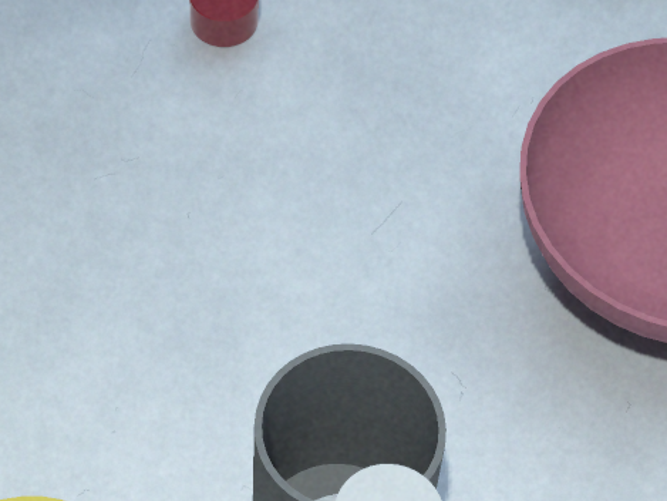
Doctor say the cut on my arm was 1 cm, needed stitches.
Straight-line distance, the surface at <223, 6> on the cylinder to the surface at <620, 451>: 30 cm.
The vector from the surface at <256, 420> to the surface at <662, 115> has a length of 30 cm.
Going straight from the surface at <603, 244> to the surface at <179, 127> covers 21 cm.
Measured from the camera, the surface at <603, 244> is 96 cm away.
